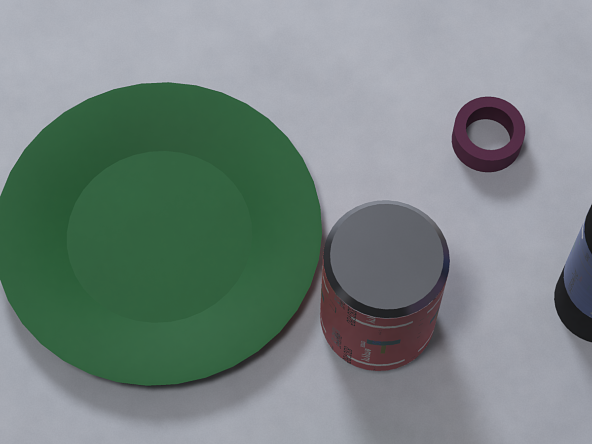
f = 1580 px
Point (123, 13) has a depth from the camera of 110.9 cm.
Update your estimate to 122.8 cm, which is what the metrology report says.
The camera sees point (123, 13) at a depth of 122.8 cm.
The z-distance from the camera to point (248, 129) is 117.3 cm.
